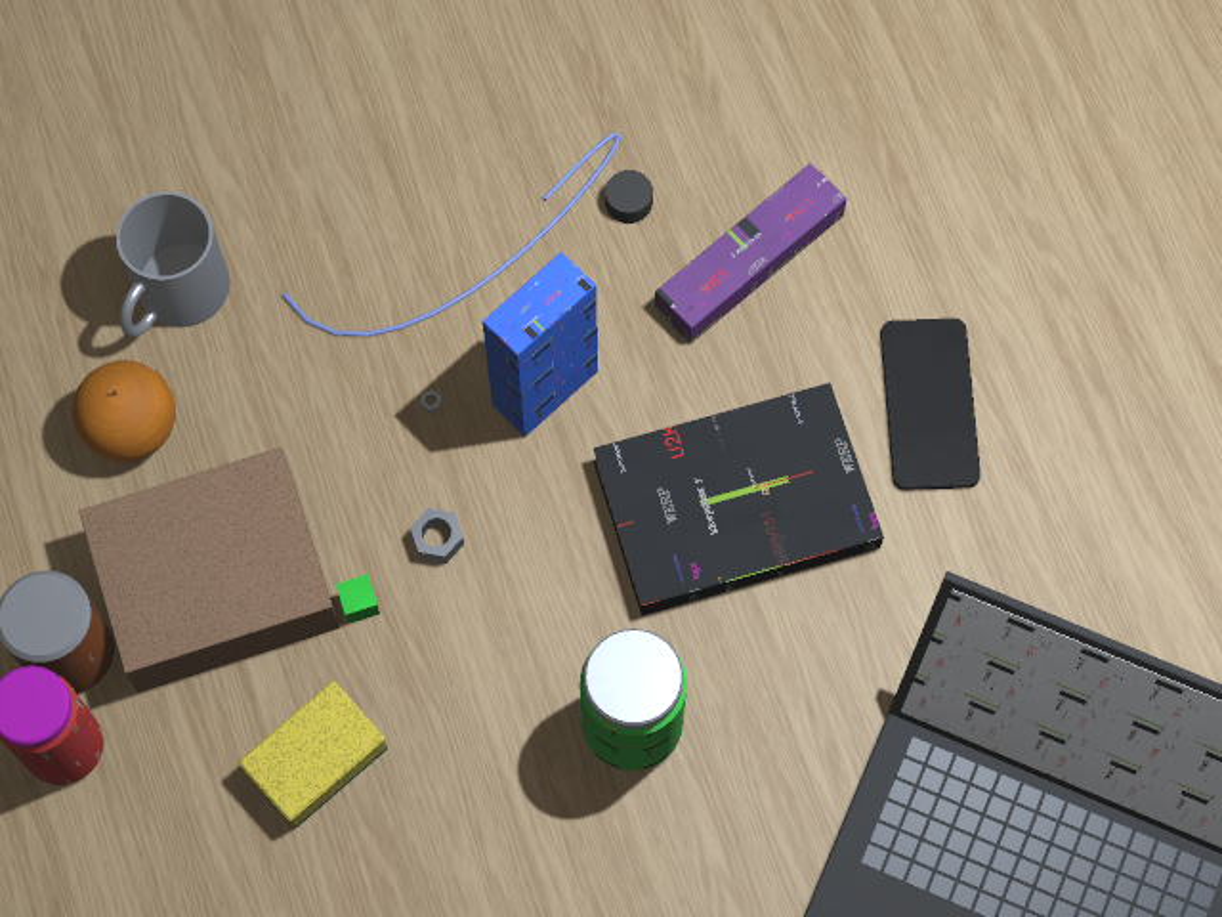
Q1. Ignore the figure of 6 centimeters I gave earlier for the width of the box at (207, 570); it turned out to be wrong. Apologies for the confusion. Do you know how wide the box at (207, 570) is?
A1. Maybe 17 centimeters.

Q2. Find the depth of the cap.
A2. 222 centimeters or so.

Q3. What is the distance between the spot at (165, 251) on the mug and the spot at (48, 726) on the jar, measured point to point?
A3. roughly 47 centimeters

